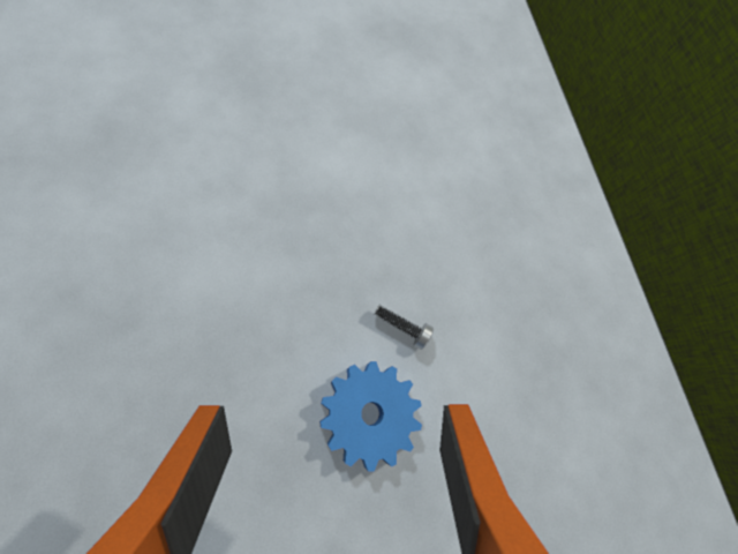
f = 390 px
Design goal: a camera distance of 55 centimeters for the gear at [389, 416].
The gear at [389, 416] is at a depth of 20 centimeters.
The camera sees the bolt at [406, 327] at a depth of 22 centimeters.
